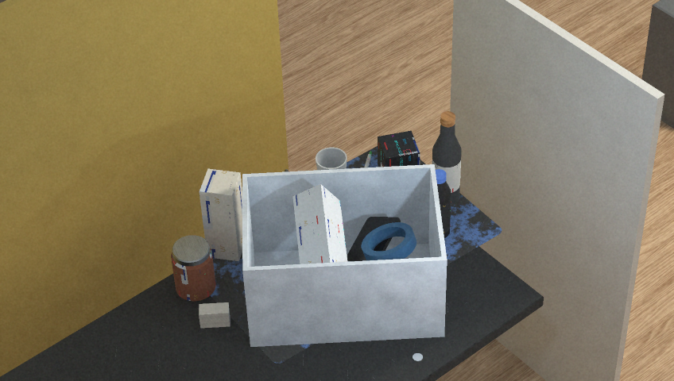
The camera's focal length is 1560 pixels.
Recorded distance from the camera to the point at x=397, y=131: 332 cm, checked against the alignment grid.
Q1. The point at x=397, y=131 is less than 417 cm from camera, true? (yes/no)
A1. yes

